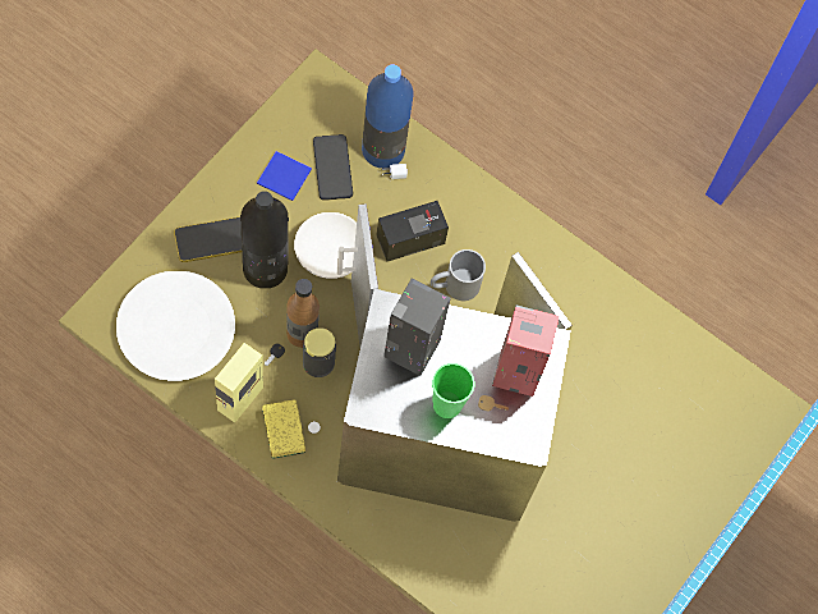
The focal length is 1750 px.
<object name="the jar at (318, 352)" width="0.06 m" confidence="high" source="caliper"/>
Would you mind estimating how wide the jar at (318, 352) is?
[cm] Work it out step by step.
True span ≈ 6.0 cm (your figure)
So the width is 6.0 cm.
